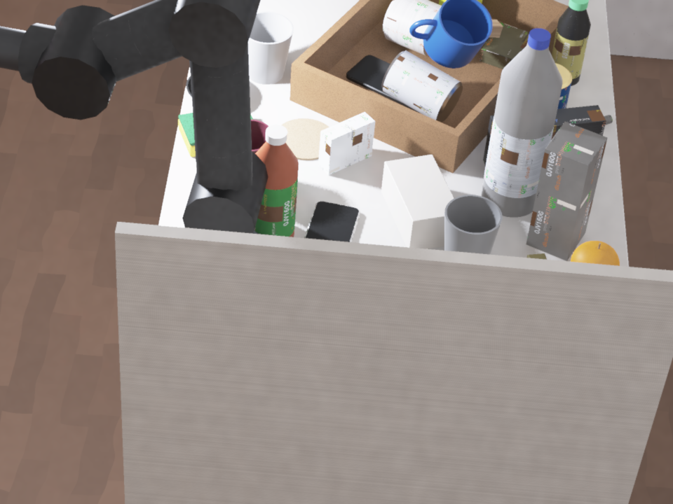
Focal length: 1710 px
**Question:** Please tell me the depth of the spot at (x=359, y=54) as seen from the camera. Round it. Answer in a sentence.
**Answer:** The camera sees the spot at (x=359, y=54) at a depth of 2.8 m.

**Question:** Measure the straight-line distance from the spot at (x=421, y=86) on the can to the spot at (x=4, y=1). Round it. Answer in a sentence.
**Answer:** The vector from the spot at (x=421, y=86) on the can to the spot at (x=4, y=1) has a length of 2 m.

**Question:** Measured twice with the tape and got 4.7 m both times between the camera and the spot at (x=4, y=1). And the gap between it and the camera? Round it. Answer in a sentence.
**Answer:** The depth at the spot at (x=4, y=1) is 4.7 m.

